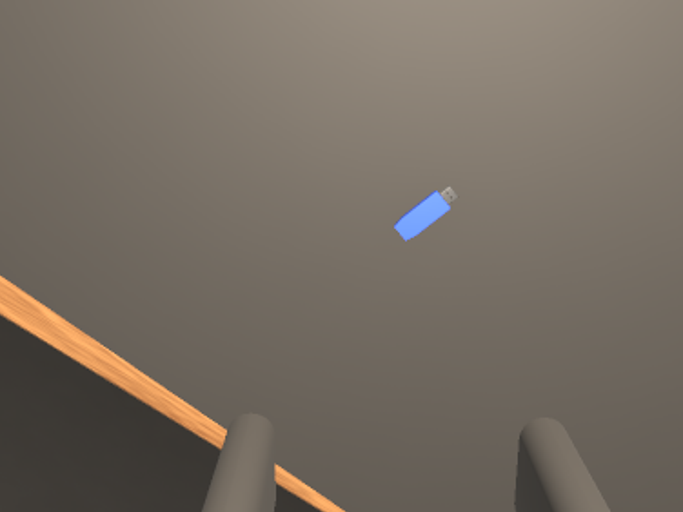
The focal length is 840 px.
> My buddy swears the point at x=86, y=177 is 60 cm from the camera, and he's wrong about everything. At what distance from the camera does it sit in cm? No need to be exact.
45 cm
